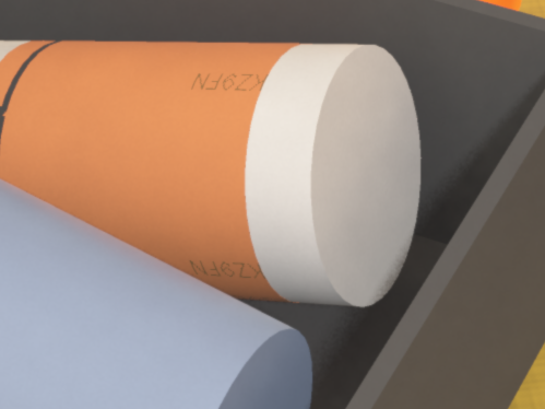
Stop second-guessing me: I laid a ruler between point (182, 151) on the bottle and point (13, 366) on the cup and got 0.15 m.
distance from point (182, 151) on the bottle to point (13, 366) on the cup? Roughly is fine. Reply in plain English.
Straight line: 0.15 m.
